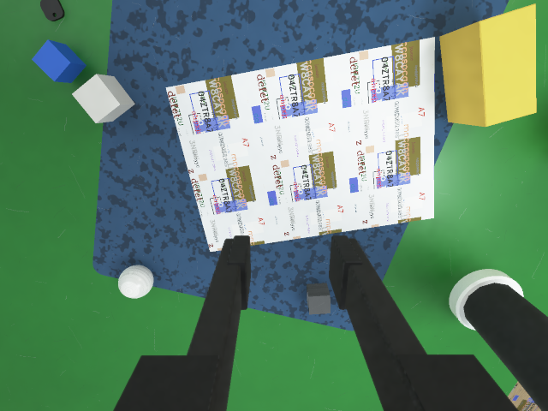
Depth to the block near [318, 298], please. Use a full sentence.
Measured from the camera, the block near [318, 298] is 396 mm away.

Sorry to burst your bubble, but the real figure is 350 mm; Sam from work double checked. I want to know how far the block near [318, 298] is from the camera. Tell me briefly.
The block near [318, 298] sits 350 mm from the camera.

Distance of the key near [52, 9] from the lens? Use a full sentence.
The distance between the lens and the key near [52, 9] is 275 mm.

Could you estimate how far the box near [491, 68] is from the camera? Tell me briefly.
The scene depth at the box near [491, 68] is 237 mm.

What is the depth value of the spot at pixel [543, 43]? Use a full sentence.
The camera is separated from the spot at pixel [543, 43] by 284 mm.

